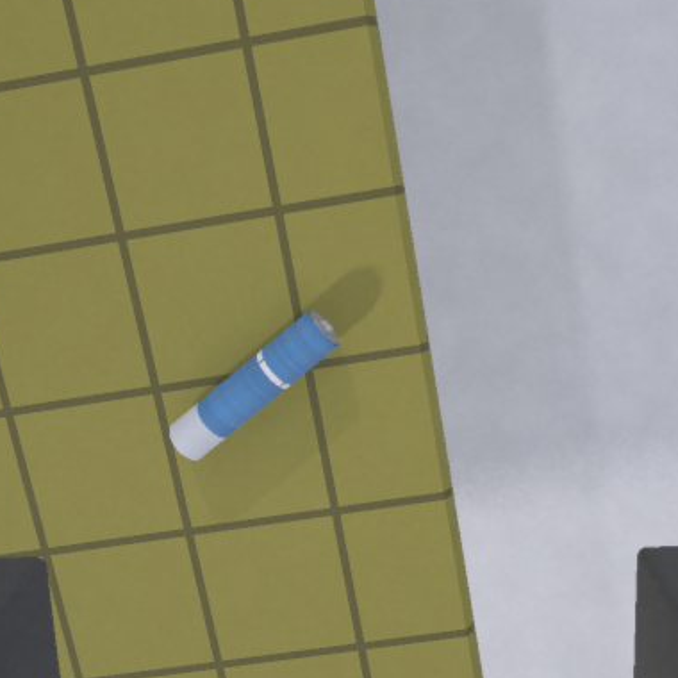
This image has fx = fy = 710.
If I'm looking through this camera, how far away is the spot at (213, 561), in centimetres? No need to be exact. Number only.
18
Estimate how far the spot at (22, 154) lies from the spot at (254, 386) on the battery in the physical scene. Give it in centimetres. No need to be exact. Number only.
8
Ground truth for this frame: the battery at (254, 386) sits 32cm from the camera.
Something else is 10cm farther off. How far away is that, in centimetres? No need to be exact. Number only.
42
